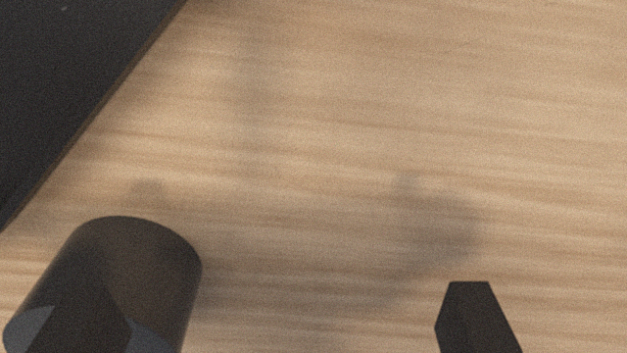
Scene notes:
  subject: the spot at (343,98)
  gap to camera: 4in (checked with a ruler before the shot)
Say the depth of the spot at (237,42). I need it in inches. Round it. 4in
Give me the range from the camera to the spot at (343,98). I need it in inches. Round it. 4in
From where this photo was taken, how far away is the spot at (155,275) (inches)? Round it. 4in
